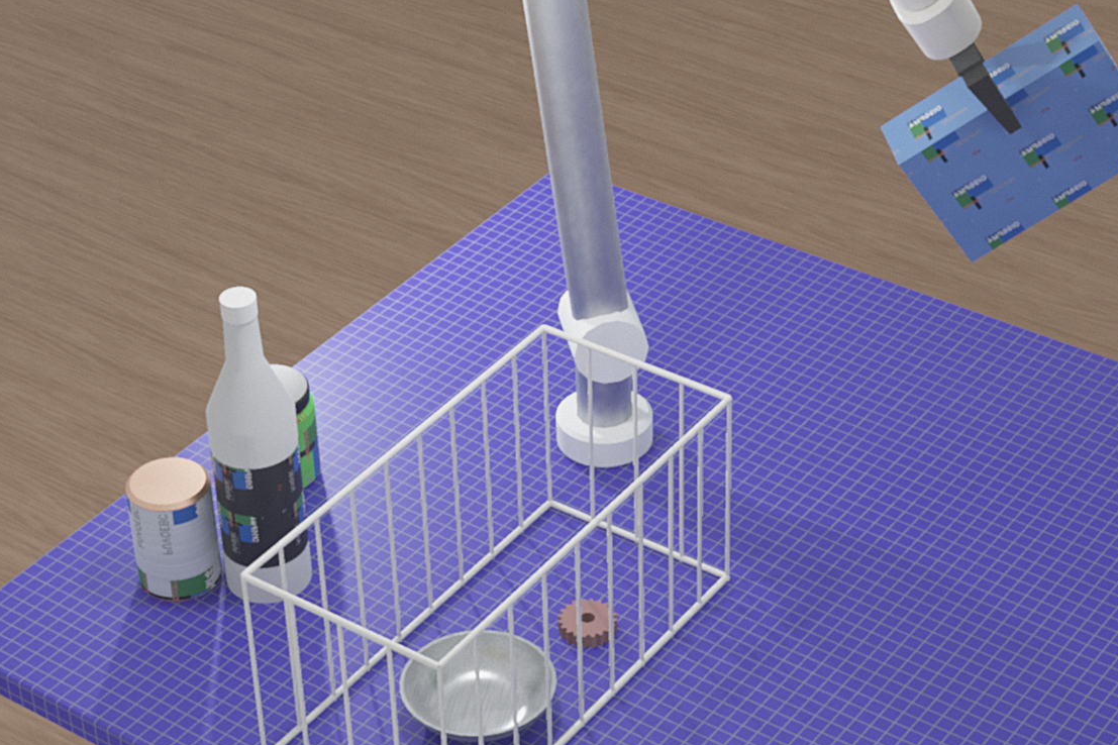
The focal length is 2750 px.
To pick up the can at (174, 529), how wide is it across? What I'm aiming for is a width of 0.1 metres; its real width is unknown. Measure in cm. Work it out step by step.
Distance ≈ 240.1 cm
Edge pixels: (133, 535), (216, 523)
Size in pixels = √((216 − 133)² + (535 − 523)²) = 84 px
Physical size = distance × size in pixels ÷ focal length = 240.1 × 84 ÷ 2750 = 7.3 cm
